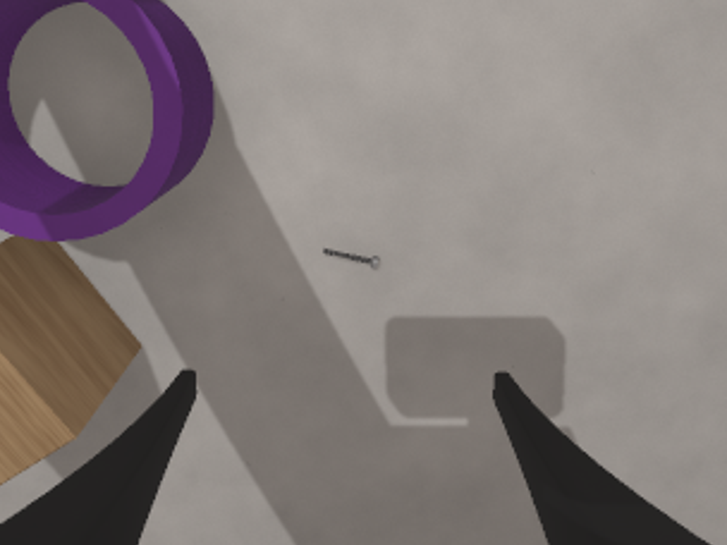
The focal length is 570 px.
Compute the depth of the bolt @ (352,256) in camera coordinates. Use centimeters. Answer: Approximately 25.3cm.
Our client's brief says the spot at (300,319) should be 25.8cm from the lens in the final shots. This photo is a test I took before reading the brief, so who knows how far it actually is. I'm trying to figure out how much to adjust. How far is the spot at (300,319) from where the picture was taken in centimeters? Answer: Approximately 26.6cm.
